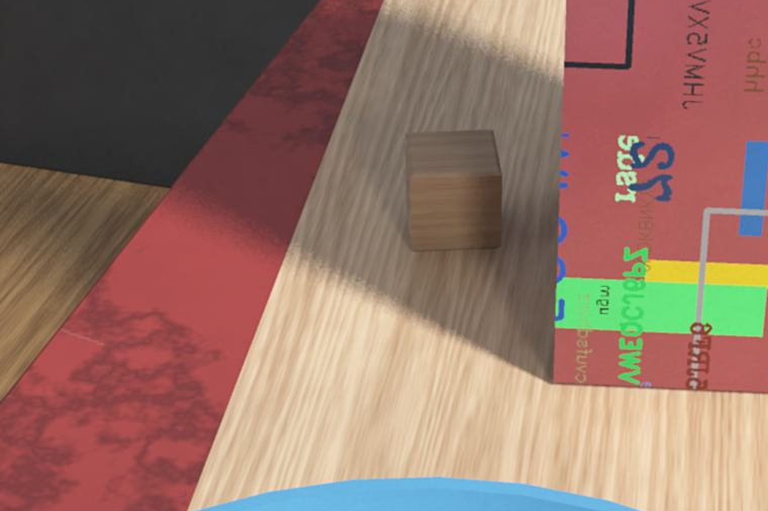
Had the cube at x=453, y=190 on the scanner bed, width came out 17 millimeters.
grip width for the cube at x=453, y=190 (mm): 17
